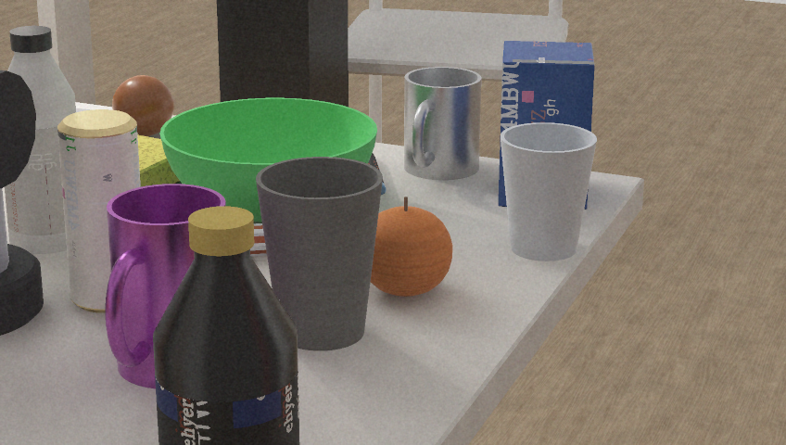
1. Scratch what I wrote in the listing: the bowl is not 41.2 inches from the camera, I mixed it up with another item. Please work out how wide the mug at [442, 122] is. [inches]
It measures about 2.5 inches.
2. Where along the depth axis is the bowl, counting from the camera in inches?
Its depth is about 52.3 inches.
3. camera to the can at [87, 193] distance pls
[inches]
Approximately 40.9 inches.
